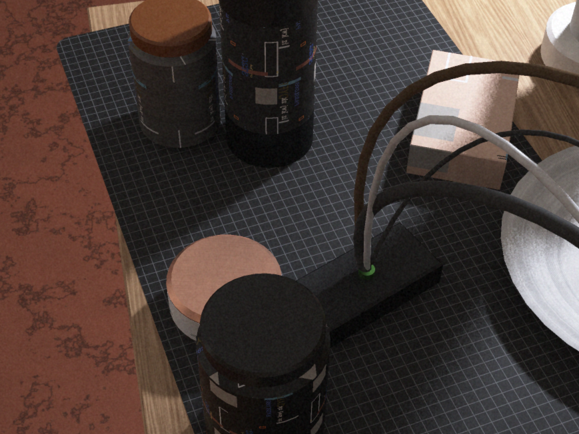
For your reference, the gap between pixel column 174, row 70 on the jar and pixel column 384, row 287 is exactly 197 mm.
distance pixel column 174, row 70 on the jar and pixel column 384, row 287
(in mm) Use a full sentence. In the real scene, pixel column 174, row 70 on the jar and pixel column 384, row 287 are separated by 197 mm, point to point.
